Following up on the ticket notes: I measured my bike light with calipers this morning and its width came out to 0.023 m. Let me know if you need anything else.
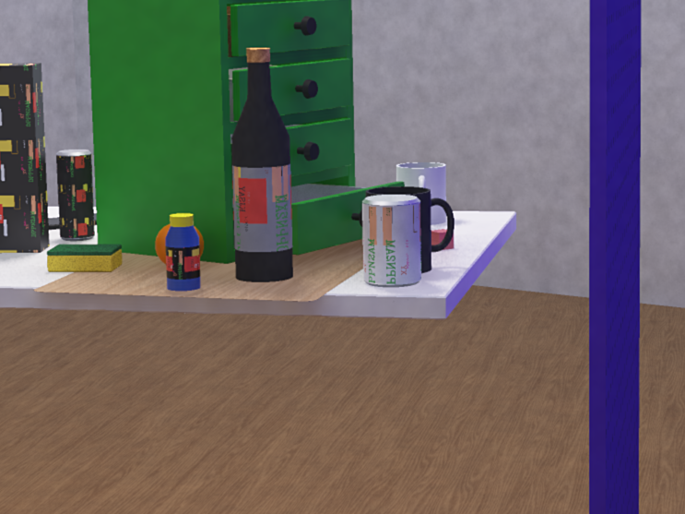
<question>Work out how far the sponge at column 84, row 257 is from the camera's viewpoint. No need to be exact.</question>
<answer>around 2.4 m</answer>
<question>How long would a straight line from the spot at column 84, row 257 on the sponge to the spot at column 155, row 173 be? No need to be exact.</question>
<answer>around 0.2 m</answer>
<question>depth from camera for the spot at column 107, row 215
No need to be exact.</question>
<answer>around 2.6 m</answer>
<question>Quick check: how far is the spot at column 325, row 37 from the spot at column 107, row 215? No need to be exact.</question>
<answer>around 0.4 m</answer>
